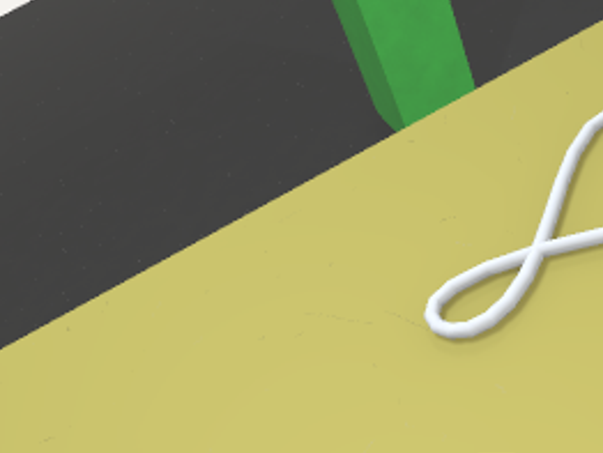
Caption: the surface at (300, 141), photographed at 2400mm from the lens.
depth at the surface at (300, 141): 2400mm
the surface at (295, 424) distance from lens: 310mm
